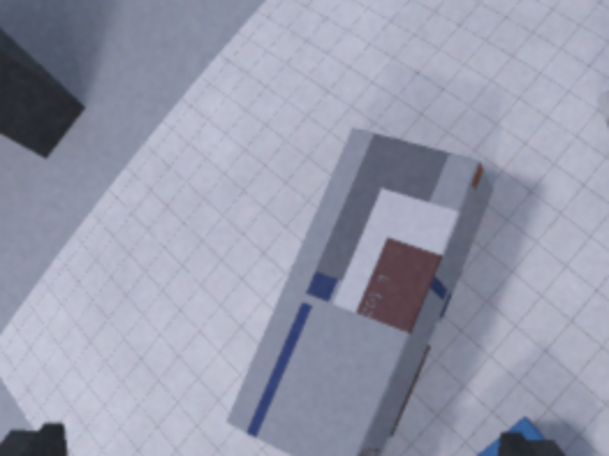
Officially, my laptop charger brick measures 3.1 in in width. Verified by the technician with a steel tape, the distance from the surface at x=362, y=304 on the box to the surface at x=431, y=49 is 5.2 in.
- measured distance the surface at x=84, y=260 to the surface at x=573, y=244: 9.6 in
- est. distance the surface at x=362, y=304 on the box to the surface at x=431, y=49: 5.2 in
